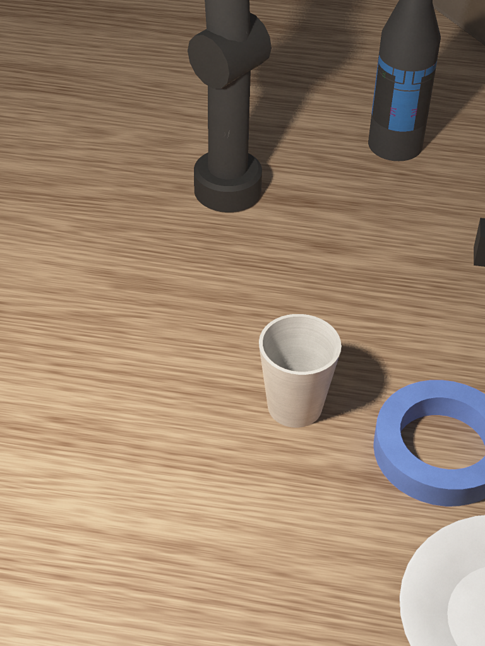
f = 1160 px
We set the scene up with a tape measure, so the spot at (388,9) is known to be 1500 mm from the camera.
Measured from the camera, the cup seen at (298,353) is 1029 mm away.
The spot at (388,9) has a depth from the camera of 1500 mm.
